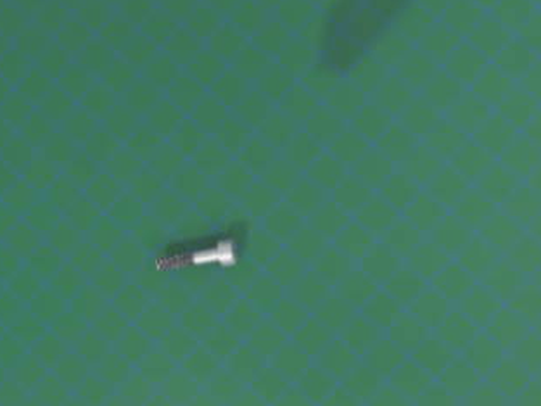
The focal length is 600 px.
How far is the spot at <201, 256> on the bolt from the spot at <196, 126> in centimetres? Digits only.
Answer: 4
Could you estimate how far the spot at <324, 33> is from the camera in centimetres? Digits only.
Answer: 18.4
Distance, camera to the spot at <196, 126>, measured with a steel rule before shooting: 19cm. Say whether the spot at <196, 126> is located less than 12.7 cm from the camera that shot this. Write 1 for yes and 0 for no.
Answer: 0
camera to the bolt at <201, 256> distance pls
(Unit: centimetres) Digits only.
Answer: 17.9
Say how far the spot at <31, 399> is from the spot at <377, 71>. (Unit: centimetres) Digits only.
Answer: 14.7
